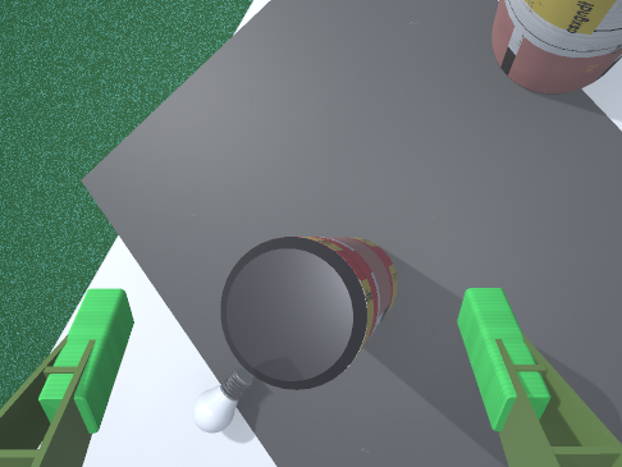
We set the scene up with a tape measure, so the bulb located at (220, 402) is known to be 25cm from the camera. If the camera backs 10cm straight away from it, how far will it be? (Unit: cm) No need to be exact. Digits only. 35
